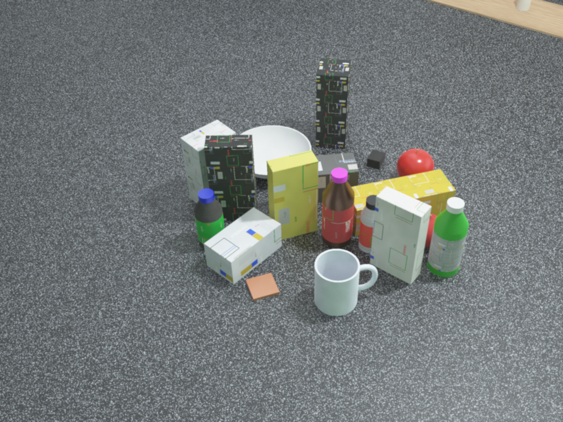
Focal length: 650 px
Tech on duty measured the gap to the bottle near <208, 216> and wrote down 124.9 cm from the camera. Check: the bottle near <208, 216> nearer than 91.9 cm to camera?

Nope.

